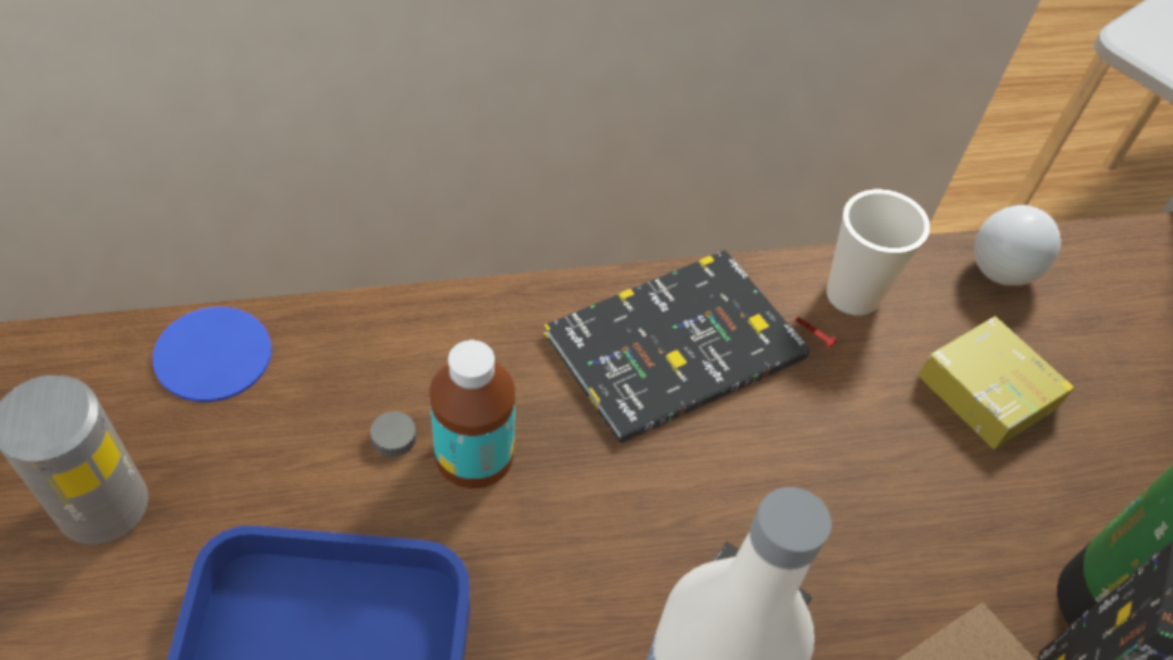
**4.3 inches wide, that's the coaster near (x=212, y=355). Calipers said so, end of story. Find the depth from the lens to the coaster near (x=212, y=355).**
The depth is 39 inches.

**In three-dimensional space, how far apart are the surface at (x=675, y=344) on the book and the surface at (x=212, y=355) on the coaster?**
17.3 inches

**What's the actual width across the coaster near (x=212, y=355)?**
I'll go with the given 4.3 inches.

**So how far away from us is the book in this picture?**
The camera is 39.3 inches from the book.

